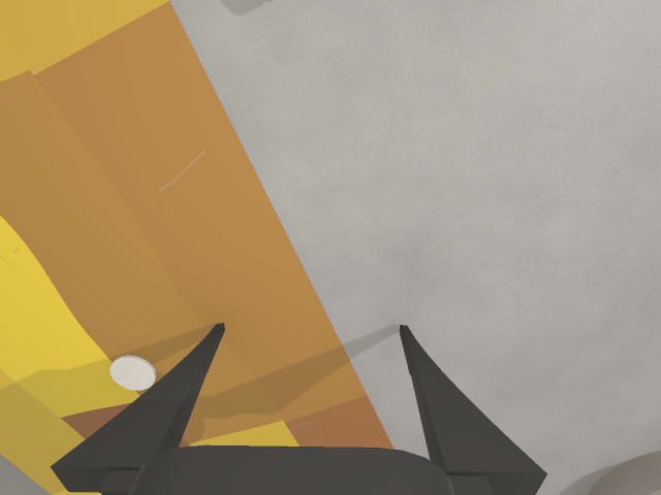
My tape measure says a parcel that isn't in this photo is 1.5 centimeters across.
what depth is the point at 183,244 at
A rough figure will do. Around 14 centimeters
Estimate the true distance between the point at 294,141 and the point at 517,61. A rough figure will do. Around 8 centimeters
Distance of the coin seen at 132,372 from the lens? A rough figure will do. Around 17 centimeters
